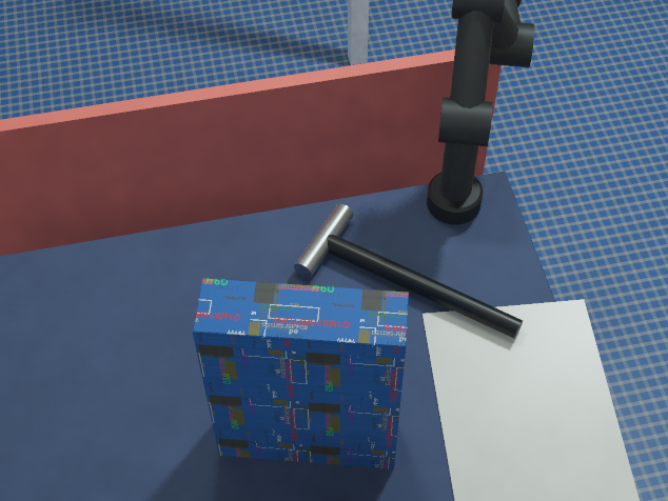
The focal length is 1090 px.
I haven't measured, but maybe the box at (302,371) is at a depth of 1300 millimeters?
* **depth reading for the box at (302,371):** 1072 millimeters
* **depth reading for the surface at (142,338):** 1348 millimeters
